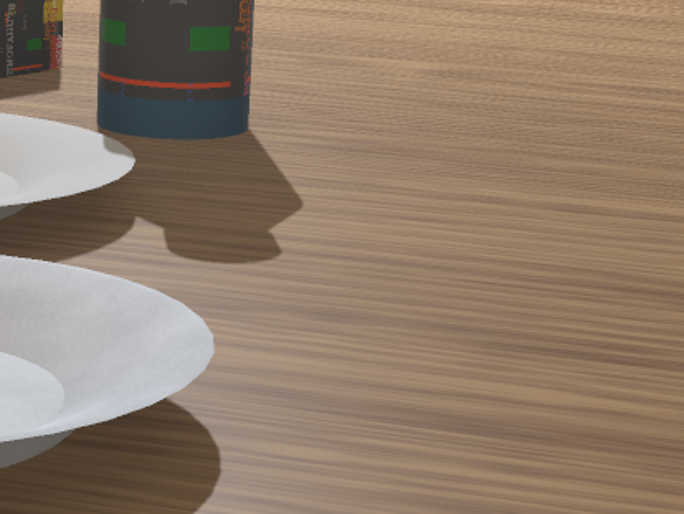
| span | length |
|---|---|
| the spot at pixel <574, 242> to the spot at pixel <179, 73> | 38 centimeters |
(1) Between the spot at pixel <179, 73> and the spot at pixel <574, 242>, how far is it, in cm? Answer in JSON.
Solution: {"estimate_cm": 38}
